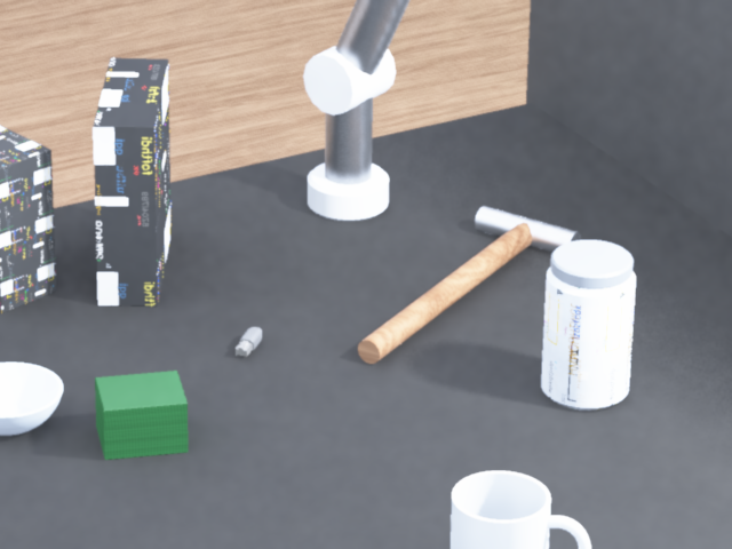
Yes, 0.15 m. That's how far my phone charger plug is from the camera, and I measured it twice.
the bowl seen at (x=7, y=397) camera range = 2.8 m
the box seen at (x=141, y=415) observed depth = 2.7 m
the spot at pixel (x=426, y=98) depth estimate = 5 m
